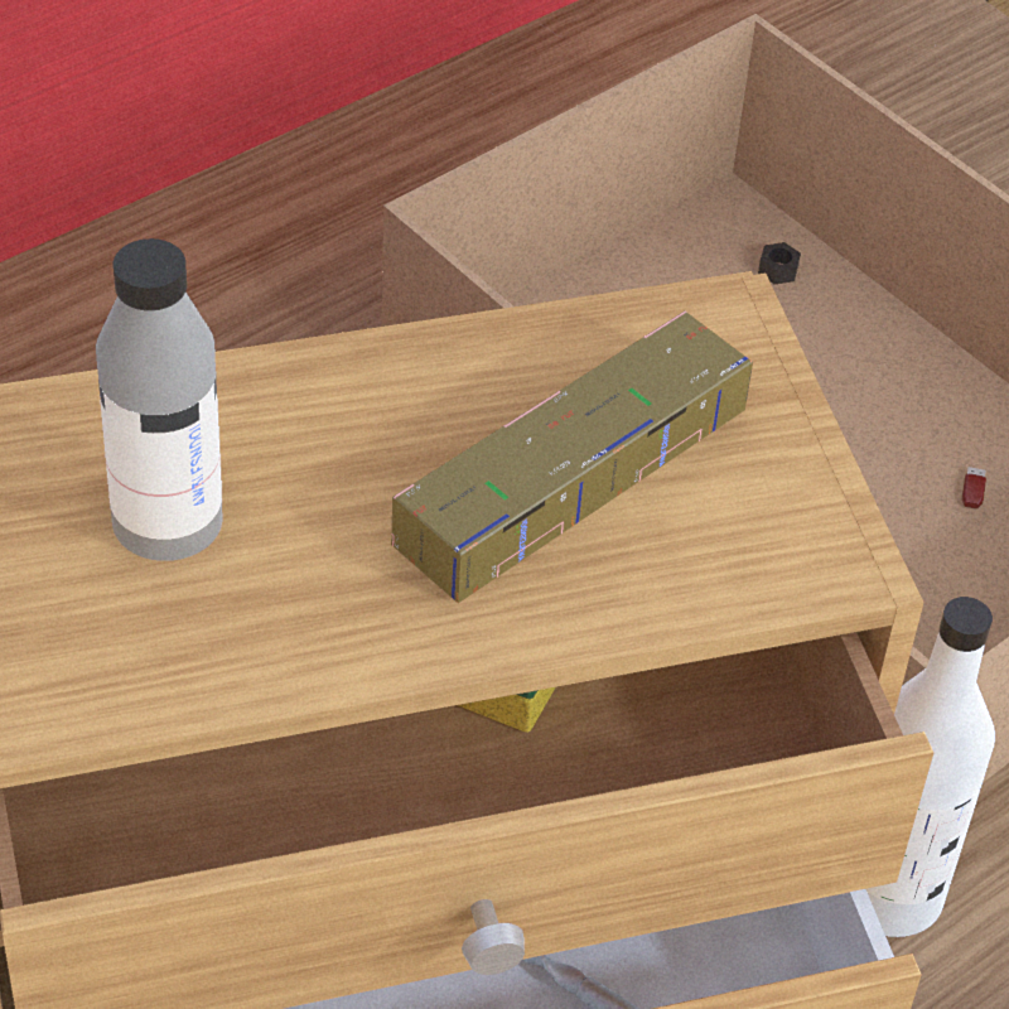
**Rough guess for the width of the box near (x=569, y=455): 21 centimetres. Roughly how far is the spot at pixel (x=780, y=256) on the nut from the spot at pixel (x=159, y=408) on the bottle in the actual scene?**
~120 centimetres

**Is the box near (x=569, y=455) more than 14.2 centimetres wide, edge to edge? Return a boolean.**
false

